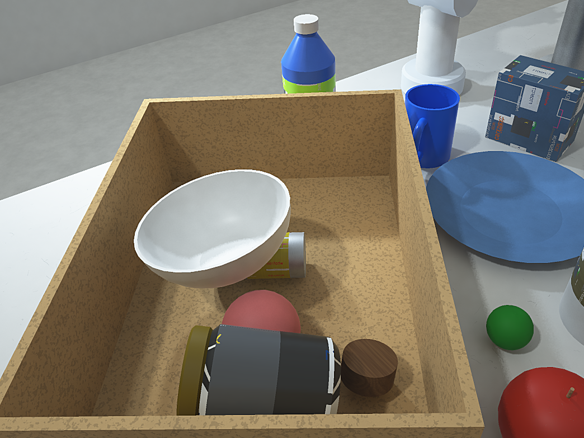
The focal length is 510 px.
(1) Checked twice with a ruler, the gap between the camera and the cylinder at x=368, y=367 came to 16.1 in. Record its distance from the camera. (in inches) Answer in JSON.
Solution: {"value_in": 16.1}
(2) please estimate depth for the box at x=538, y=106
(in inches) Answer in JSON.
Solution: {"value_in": 24.9}
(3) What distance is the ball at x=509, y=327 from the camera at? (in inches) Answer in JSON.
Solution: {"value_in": 17.1}
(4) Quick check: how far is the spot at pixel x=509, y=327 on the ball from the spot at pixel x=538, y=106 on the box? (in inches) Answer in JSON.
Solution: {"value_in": 13.1}
